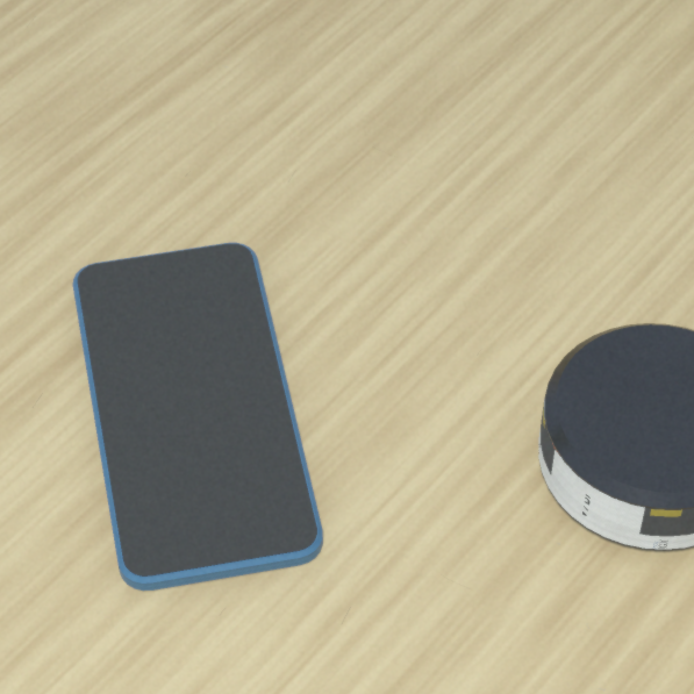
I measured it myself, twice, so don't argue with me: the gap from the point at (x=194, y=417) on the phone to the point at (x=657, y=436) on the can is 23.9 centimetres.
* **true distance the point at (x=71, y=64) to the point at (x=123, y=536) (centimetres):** 35.8
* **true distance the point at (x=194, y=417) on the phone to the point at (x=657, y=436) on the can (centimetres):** 23.9
